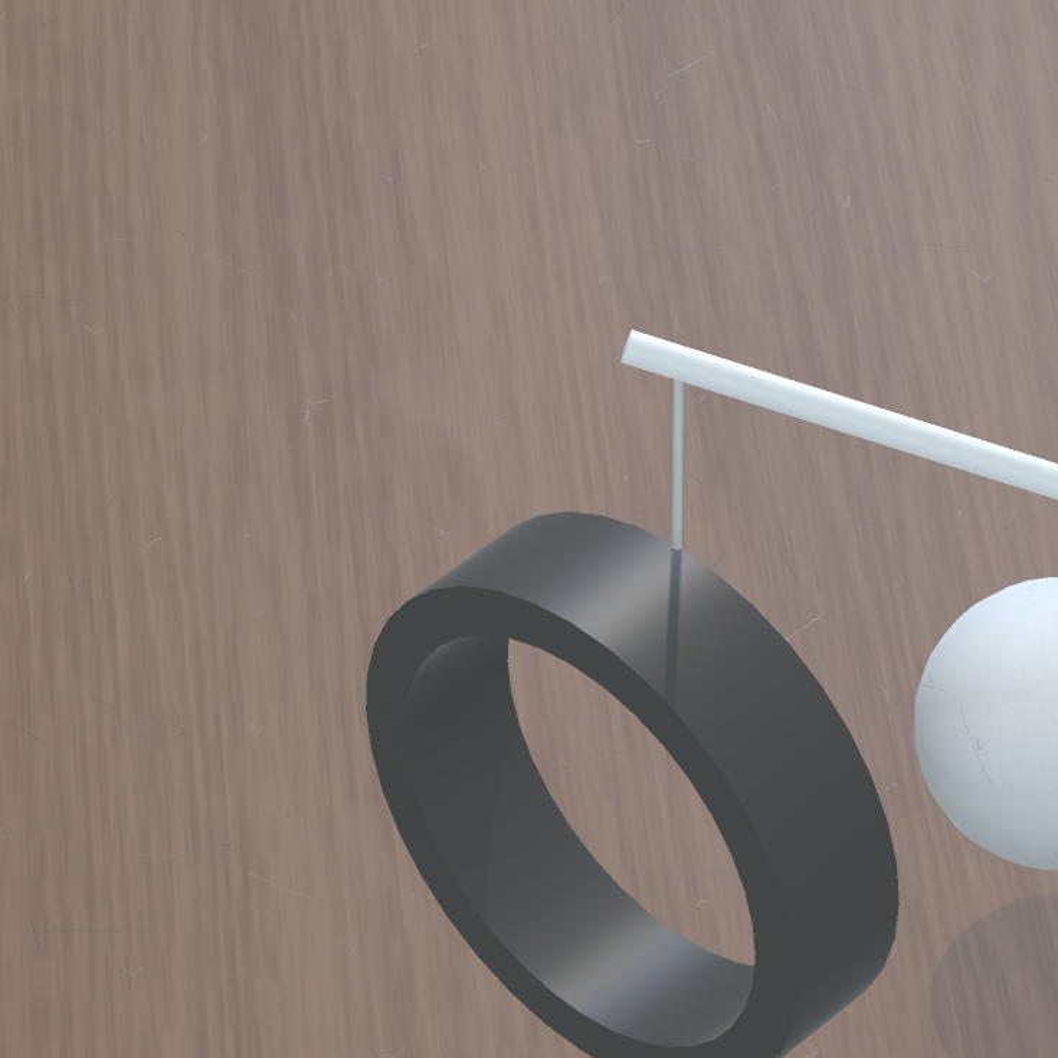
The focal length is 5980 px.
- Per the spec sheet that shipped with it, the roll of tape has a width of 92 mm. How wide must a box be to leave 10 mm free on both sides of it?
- 112 mm
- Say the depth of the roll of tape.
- 913 mm
